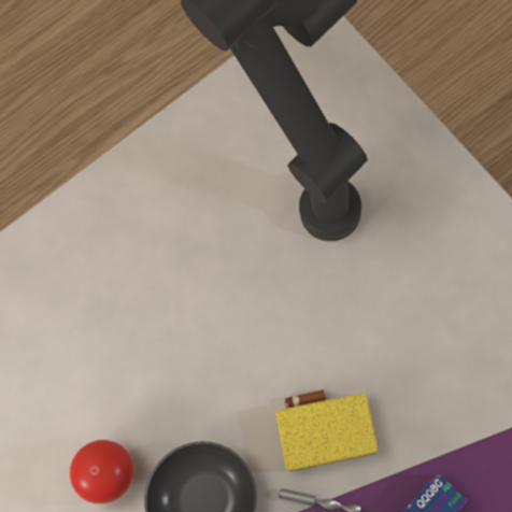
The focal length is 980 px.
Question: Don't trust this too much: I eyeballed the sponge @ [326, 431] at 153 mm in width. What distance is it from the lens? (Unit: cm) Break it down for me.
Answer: Physical span ≈ 7.2 cm
Endpoints: (320, 401), (332, 461)
Apparent span = sqrt((332 - 320)^2 + (461 - 401)^2) = 61 px
Depth = focal length * physical span / apparent span = 980 * 7.2 / 61 = 115.7 cm
